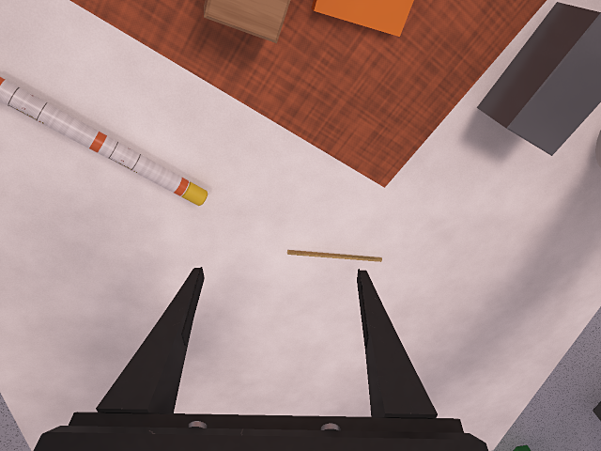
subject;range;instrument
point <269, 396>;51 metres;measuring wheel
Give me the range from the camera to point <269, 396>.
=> Roughly 0.432 metres. The 51 metres figure must have the wrong number or unit.
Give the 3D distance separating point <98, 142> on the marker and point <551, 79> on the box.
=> Around 0.257 metres.
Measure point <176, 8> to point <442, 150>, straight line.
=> Around 0.191 metres.
